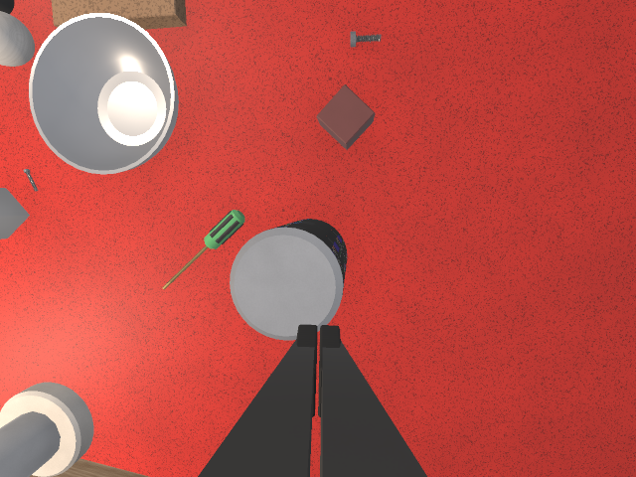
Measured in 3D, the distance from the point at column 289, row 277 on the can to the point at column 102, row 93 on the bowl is 10.4 inches.
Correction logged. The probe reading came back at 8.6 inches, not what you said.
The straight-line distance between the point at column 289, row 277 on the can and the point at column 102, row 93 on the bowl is 8.6 inches.
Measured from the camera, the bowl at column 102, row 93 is 10.4 inches away.
